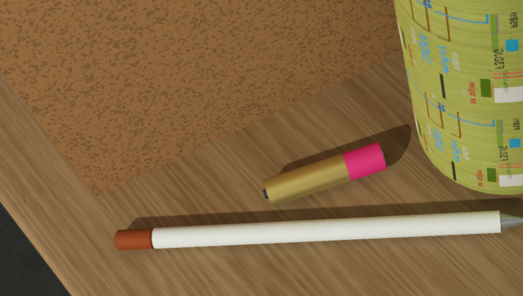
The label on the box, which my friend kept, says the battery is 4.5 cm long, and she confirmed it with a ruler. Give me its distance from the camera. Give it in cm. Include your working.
Actual span ≈ 4.5 cm (as stated)
Opposite edges: (264, 194), (383, 155)
Span in pixels = √((383 − 264)² + (194 − 155)²) = 125 px
Focal length ≈ 1100 px
Depth = focal length × actual span / span in pixels = 1100 × 4.5 / 125 = 39.6 cm
